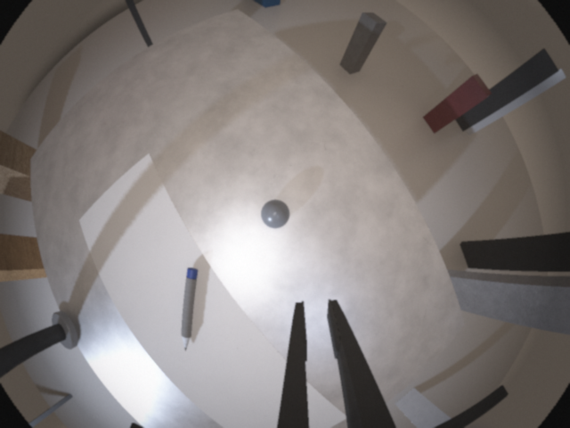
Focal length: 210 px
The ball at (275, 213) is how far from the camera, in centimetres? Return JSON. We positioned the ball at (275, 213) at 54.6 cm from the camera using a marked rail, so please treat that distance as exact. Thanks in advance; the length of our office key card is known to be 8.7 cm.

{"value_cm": 54.6}

